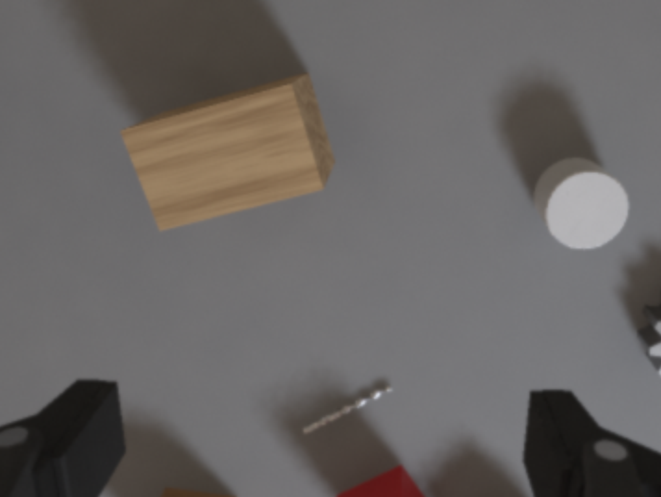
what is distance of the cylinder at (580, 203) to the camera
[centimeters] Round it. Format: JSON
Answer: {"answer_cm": 24}
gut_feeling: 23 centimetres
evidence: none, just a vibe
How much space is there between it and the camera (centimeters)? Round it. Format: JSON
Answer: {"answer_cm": 24}
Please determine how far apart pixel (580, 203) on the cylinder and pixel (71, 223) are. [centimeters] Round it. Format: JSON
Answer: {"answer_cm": 22}
